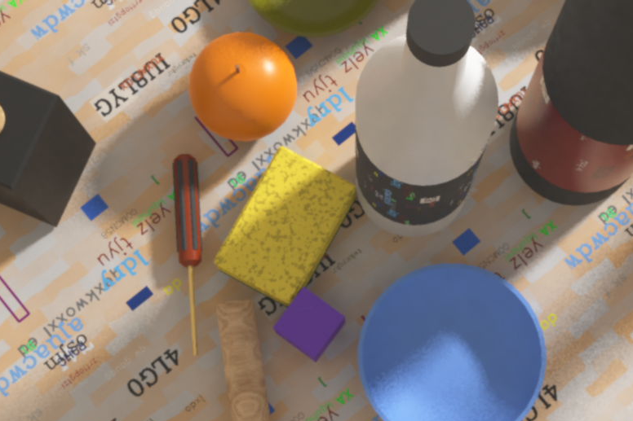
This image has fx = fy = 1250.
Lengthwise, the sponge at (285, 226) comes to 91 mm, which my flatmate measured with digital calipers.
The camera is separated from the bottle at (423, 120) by 624 mm.
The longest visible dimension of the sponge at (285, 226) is 91 mm.
